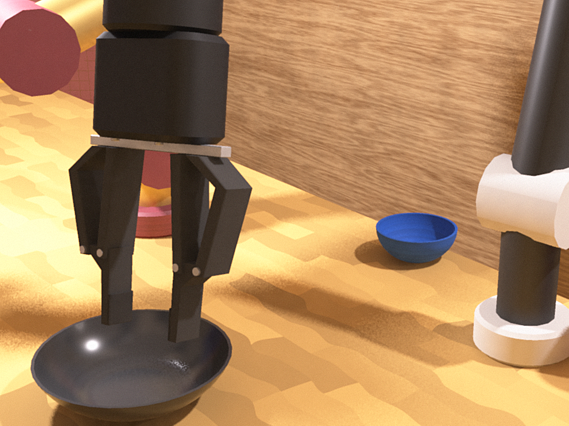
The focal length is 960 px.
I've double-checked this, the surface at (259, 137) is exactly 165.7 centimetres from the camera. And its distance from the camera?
165.7 centimetres
